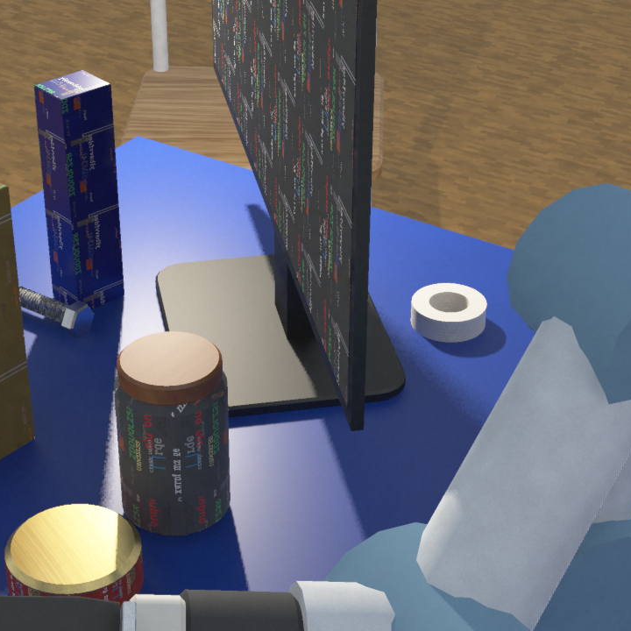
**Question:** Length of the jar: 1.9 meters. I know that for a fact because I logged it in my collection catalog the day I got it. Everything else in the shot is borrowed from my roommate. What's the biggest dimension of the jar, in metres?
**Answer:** It looks closer to 0.134 meters, so I'd double-check that 1.9 meters.

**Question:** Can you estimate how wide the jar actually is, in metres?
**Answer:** 0.071 meters

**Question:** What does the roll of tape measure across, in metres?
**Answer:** 0.058 meters

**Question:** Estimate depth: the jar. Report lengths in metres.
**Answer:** 0.979 meters

